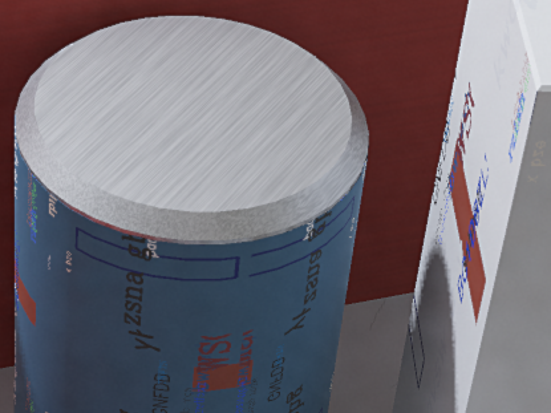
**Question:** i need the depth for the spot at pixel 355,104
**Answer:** 40.6 cm.

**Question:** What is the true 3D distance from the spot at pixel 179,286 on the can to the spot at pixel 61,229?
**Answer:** 2.7 cm.

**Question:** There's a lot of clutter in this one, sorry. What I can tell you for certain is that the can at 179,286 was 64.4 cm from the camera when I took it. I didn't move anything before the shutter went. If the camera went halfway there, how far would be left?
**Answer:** 32.2 cm.

